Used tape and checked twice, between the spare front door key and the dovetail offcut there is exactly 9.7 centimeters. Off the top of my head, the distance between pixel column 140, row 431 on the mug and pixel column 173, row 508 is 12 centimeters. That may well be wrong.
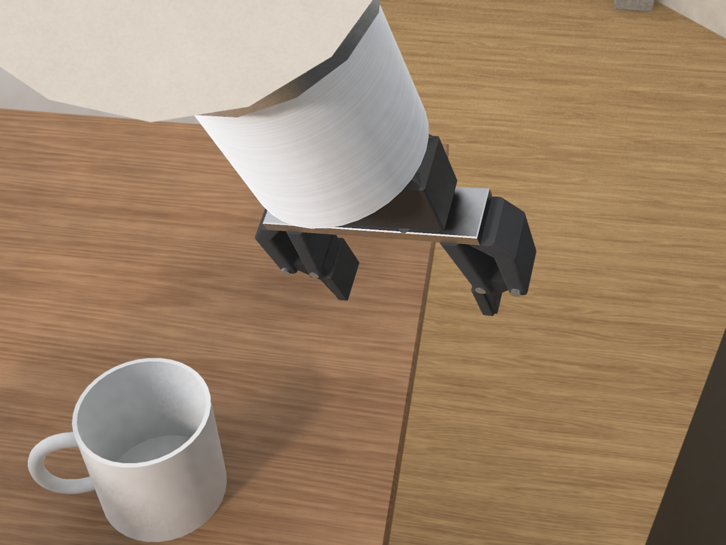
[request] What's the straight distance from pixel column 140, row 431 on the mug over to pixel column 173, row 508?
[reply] 8.8 centimeters
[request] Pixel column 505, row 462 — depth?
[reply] 170.5 centimeters
